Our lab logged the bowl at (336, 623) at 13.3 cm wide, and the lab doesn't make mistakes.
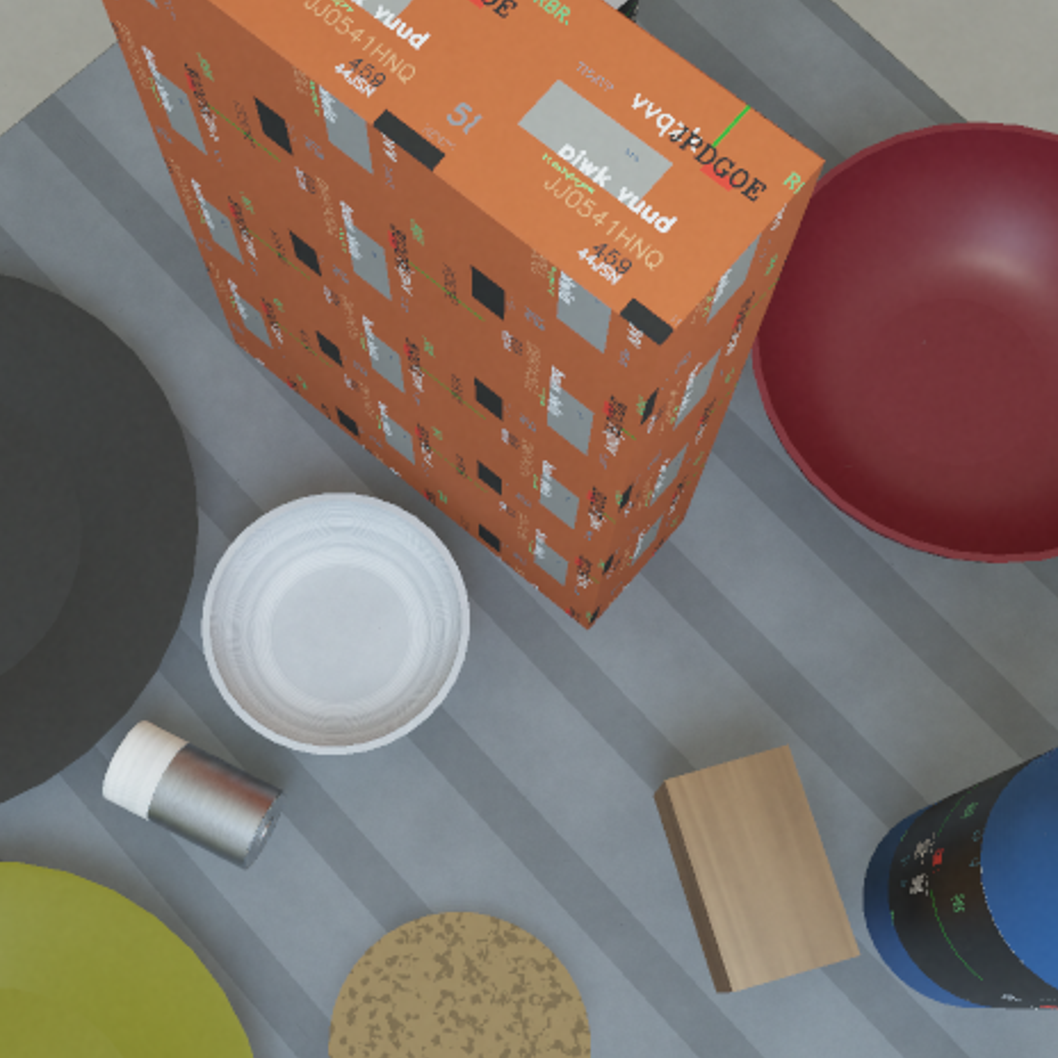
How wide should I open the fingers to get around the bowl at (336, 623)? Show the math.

Real span: about 13.3 cm (your figure)
So the width is 13.3 cm.
